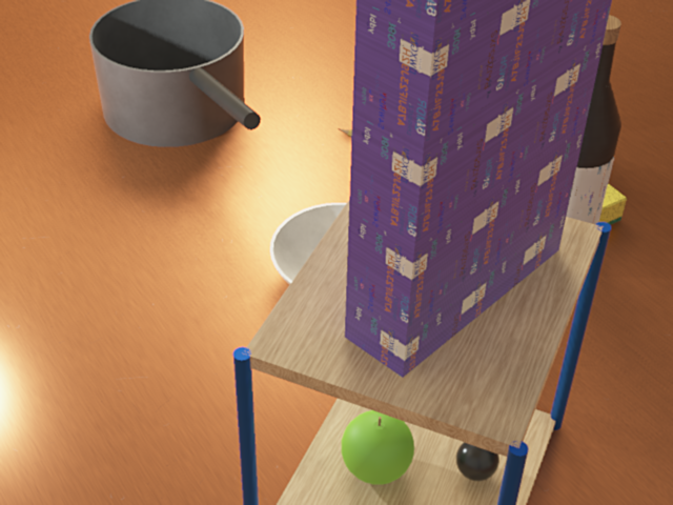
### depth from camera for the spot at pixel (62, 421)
1021 mm.

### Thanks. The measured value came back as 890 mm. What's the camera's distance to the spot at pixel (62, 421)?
890 mm.

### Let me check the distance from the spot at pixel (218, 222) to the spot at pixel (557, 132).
528 mm.

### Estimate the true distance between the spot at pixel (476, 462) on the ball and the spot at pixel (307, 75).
648 mm.

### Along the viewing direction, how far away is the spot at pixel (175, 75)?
1130 mm.

